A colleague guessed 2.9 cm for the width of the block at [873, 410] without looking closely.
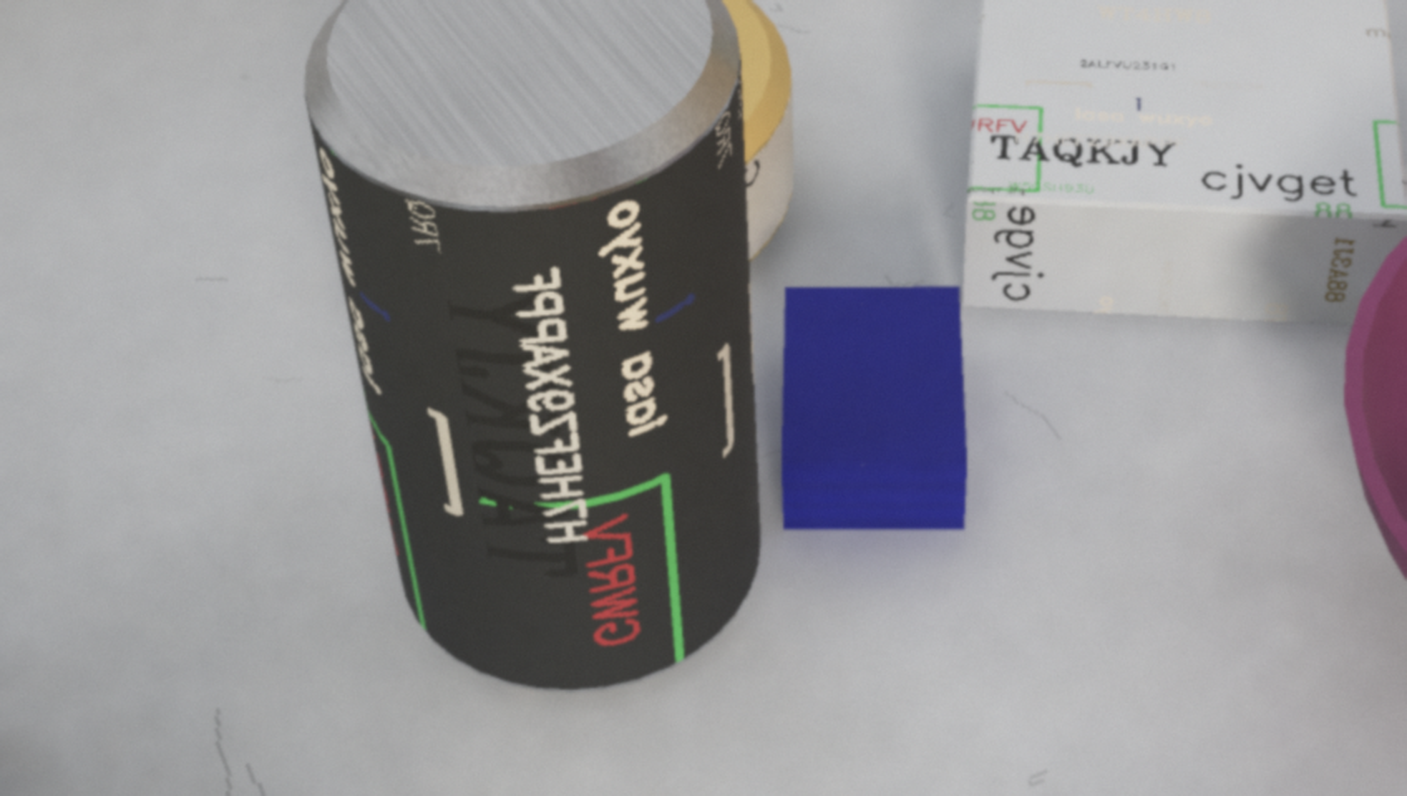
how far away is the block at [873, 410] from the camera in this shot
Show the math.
Actual span ≈ 3.3 cm
Edges: (782, 408), (964, 408)
Span in the image = 964 - 782 = 182 px
Focal length ≈ 2590 px
Distance from the camera = focal length · actual span / span in the image = 2590 · 3.3 / 182 = 47.0 cm
